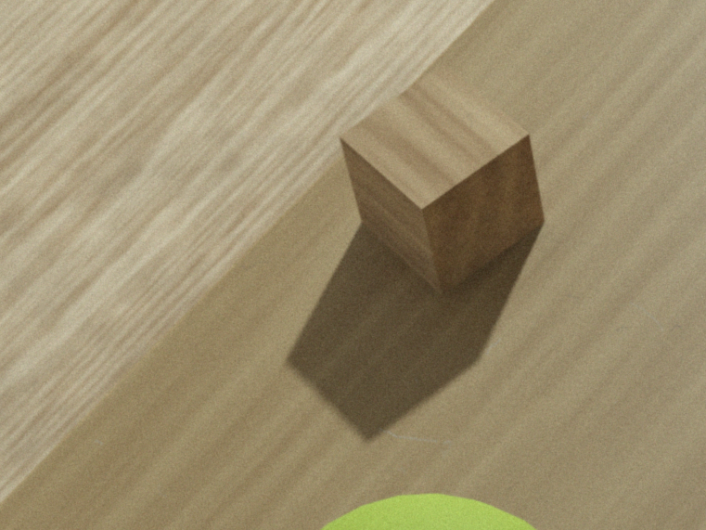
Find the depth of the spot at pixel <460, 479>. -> 51.3 cm
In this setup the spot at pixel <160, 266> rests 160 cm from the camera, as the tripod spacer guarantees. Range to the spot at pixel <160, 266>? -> 160 cm
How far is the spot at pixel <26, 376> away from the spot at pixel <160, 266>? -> 10.8 cm
